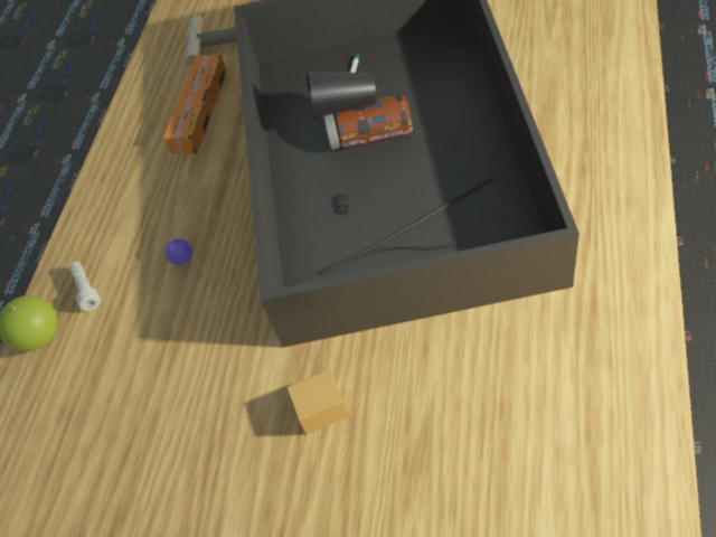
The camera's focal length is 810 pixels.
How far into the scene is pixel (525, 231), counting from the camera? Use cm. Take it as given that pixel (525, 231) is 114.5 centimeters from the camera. 114.5 cm
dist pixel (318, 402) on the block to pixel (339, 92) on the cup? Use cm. About 47.2 cm
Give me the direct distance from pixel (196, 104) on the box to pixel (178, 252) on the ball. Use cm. About 30.4 cm
